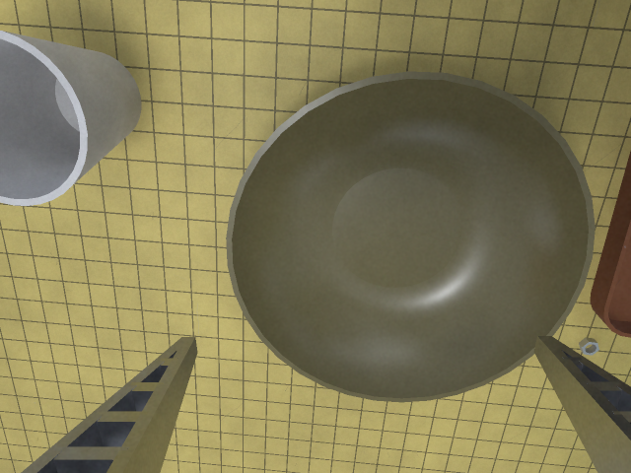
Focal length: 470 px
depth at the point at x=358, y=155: 10.1 inches.
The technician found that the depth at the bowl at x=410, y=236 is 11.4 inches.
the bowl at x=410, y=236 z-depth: 11.4 inches.
